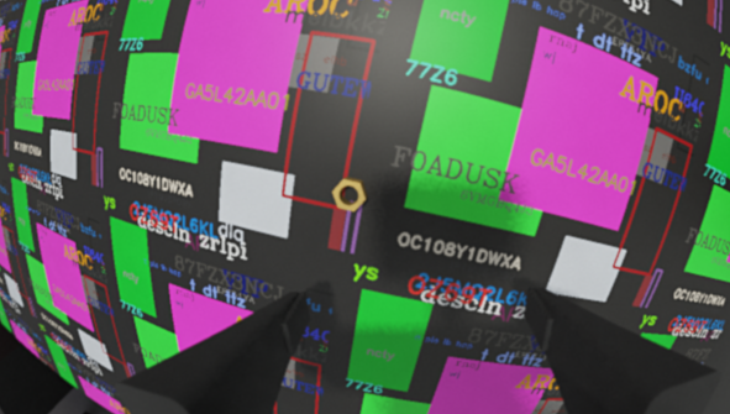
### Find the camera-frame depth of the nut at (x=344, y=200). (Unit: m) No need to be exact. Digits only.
0.15

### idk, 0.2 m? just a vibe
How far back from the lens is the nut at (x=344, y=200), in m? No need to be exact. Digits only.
0.15

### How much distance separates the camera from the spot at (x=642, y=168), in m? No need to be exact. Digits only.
0.13

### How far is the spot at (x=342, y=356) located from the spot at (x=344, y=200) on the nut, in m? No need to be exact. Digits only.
0.09

